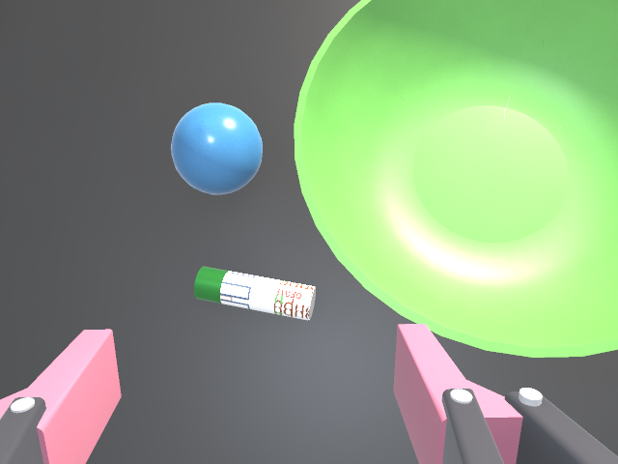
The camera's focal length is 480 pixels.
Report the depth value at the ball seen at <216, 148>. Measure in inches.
7.5 in
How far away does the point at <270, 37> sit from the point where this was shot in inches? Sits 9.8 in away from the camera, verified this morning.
9.8 in
